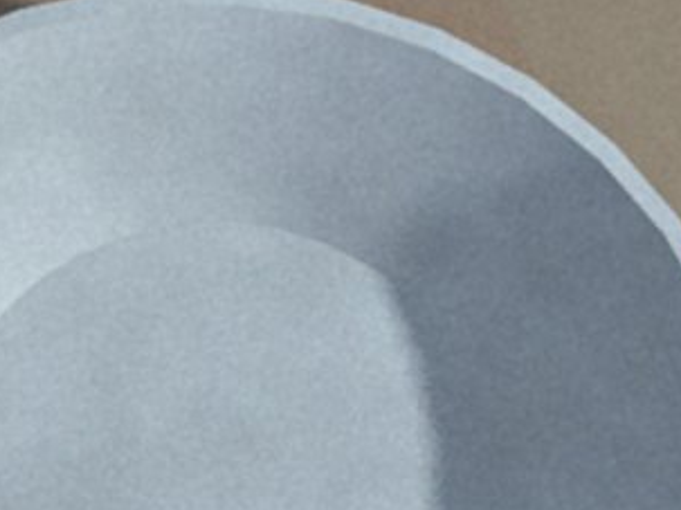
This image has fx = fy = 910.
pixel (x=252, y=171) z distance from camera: 0.143 m
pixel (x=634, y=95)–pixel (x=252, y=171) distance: 0.065 m
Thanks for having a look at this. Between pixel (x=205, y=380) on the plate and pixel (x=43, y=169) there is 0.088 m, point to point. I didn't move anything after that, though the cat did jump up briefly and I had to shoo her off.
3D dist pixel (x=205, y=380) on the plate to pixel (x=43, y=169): 0.088 m
